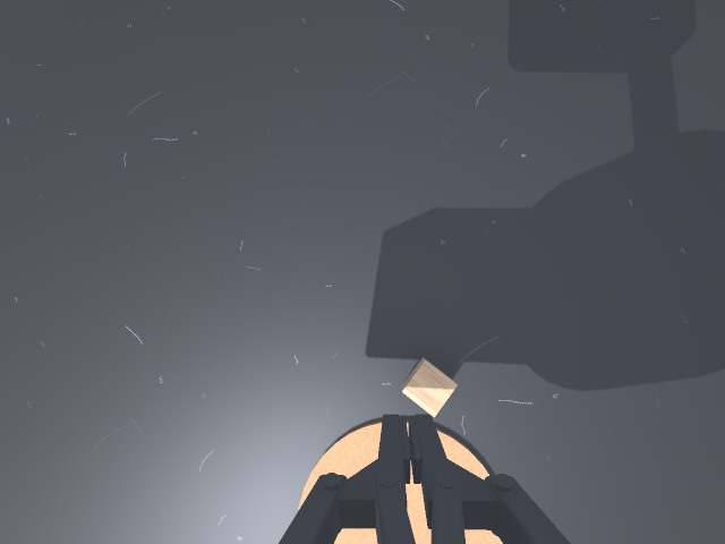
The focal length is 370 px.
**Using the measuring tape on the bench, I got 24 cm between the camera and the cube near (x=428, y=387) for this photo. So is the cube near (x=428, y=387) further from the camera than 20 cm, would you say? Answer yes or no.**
yes

